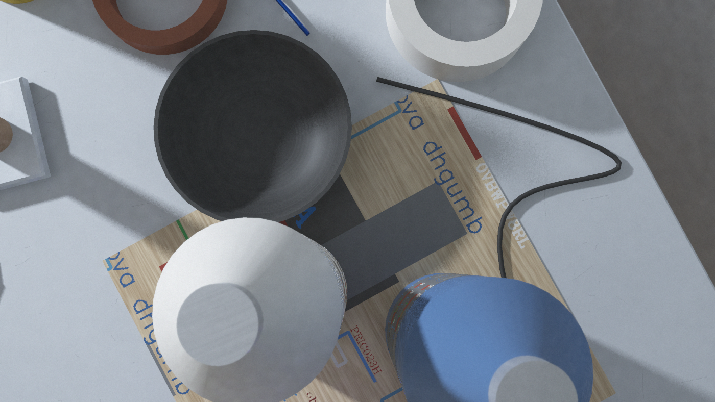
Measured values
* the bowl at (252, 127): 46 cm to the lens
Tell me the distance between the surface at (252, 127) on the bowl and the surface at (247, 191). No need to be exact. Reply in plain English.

4 cm

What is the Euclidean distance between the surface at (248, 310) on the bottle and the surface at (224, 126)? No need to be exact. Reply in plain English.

I get 26 cm.

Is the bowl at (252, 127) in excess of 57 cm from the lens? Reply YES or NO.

NO.

